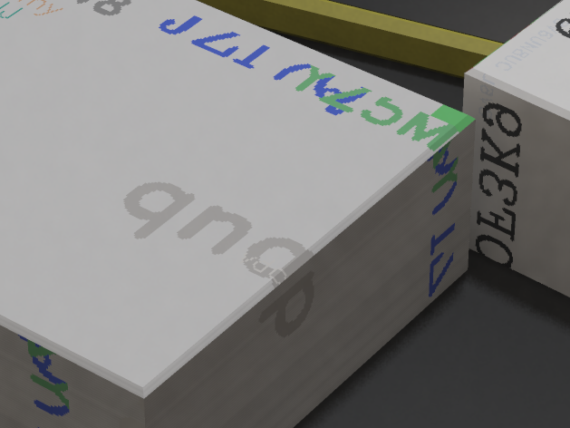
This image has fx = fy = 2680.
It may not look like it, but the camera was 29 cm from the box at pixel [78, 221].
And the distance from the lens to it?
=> 29 cm.
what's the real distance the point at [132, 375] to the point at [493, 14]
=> 10.2 cm.
